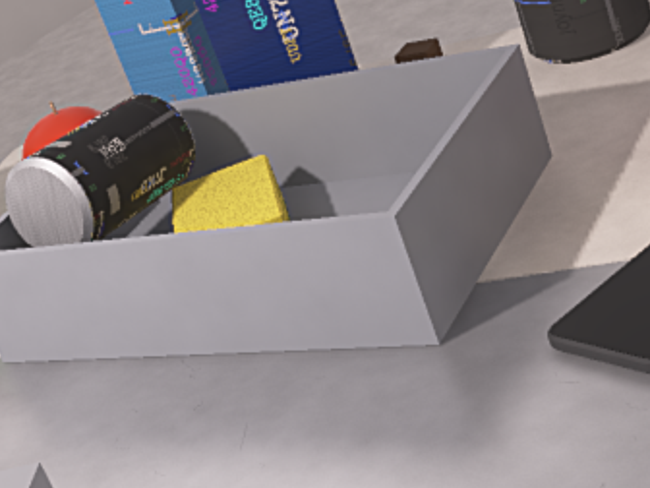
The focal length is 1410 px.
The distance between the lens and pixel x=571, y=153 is 0.86 metres.
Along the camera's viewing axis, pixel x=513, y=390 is 0.66 metres out.
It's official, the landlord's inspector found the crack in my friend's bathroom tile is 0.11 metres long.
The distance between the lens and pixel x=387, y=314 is 0.719 metres.
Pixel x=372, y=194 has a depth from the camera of 0.898 metres.
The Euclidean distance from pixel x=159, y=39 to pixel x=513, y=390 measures 0.472 metres.
